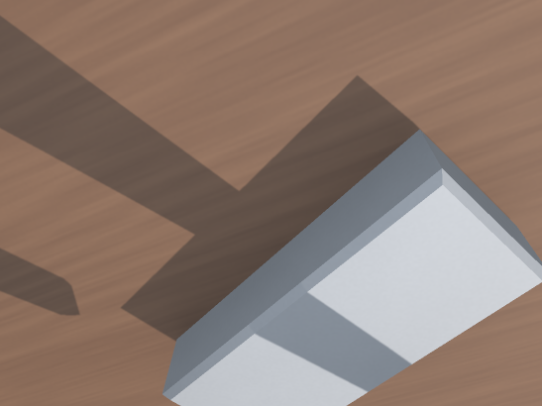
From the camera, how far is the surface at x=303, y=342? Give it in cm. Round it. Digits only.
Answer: 9
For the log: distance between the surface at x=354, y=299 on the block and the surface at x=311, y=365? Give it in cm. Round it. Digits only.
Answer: 2
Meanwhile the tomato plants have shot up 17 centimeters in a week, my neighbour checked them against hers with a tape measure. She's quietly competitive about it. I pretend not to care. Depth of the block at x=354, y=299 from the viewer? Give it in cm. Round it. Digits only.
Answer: 9
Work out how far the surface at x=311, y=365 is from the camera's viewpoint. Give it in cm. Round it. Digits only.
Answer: 10
